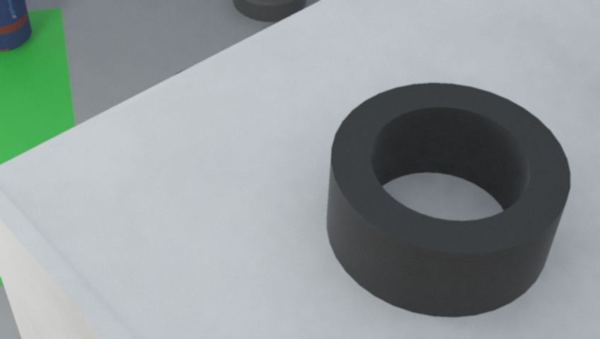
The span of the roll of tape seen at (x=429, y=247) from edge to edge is 0.108 meters.
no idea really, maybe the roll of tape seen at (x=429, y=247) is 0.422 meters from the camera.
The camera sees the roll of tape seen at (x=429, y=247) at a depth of 0.409 meters.
